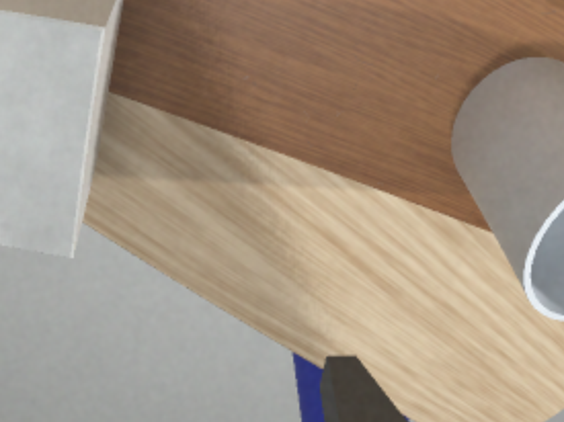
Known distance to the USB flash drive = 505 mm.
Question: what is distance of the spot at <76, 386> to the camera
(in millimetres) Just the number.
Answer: 1698

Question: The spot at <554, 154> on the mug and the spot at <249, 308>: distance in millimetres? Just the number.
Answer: 201

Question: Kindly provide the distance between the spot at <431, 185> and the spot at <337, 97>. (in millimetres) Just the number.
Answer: 76

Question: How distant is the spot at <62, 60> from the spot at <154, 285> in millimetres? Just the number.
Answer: 1341

